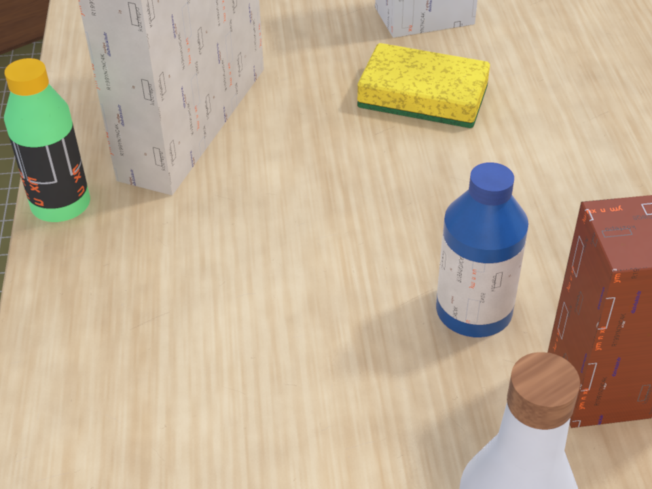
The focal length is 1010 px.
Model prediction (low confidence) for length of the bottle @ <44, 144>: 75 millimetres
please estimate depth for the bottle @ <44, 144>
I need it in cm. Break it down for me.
True span ≈ 14.0 cm
Opposite edges: (23, 59), (63, 221)
Span in pixels = √((63 - 23)² + (221 - 59)²) = 167 px
Depth = focal length × true span / span in pixels = 1010 × 14.0 / 167 = 84.7 cm
